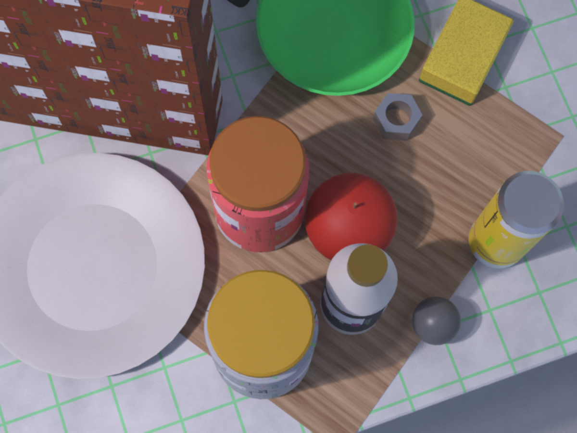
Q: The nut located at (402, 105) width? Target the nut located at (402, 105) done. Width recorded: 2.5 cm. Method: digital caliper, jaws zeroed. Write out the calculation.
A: Physical size ≈ 2.5 cm (as stated)
So the width is 2.5 cm.
